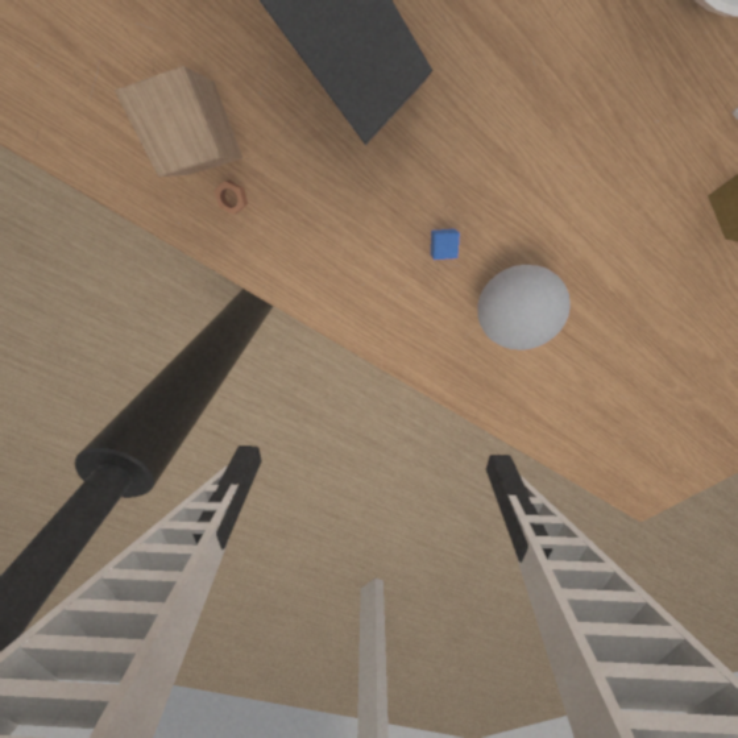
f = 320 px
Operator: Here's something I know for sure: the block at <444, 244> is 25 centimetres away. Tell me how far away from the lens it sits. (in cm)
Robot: 25
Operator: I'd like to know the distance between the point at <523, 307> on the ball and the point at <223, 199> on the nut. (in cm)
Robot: 23.7
